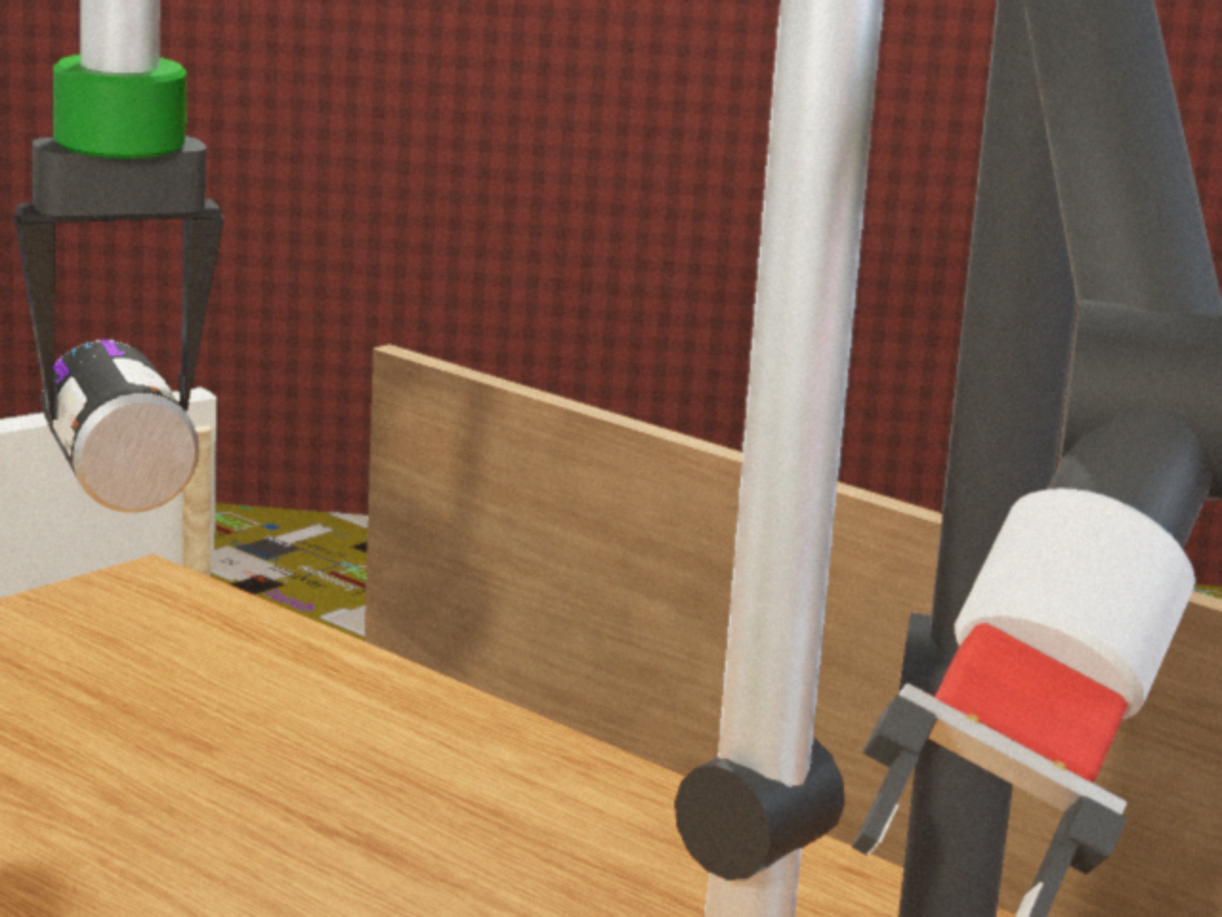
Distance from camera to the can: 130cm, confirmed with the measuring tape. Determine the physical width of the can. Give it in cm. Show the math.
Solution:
Depth = 130.0 cm (your figure)
Edge pixels: (67, 461), (170, 392)
Apparent span = √((170 − 67)² + (461 − 392)²) = 124 px
Focal length ≈ 2320 px
Real span = depth × apparent span / focal length = 130.0 × 124 / 2320 = 6.9 cm
